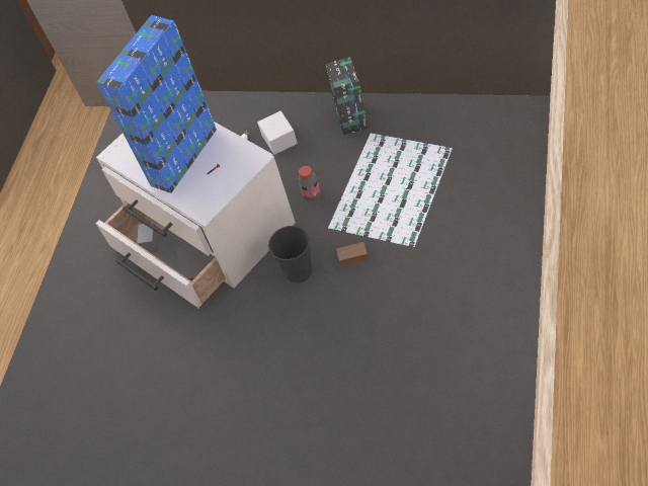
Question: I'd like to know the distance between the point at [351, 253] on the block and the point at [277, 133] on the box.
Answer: Approximately 40 cm

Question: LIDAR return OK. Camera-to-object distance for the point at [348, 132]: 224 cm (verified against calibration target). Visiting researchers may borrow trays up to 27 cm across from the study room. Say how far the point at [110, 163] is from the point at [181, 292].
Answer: Approximately 32 cm

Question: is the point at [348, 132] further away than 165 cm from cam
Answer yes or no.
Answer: Yes

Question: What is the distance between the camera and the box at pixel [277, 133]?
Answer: Approximately 221 cm

